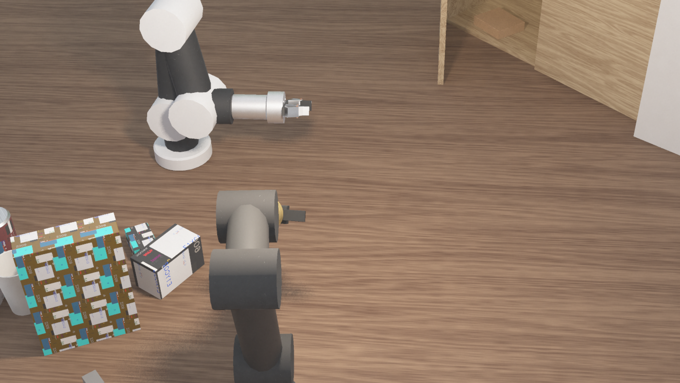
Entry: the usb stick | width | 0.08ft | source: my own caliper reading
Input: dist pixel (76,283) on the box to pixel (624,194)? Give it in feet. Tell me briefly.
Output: Close to 3.7ft.
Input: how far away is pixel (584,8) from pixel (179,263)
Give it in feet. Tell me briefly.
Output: Roughly 3.6ft in a straight line.
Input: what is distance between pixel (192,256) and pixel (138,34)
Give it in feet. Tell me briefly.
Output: Just about 3.3ft.
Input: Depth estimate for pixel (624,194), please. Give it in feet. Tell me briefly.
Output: Roughly 6.5ft from the viewpoint.
